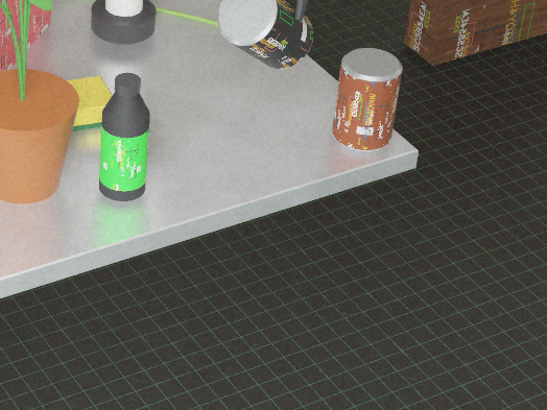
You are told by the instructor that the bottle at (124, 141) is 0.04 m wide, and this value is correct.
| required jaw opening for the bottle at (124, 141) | 0.04 m |
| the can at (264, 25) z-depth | 1.47 m |
